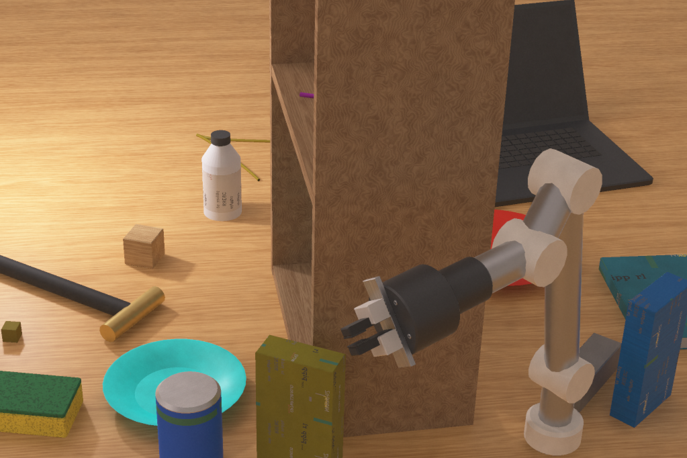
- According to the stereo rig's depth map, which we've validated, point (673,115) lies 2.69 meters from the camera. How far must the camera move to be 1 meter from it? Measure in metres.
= 1.69
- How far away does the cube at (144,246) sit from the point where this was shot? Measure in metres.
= 2.09
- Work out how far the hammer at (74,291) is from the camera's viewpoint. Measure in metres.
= 2
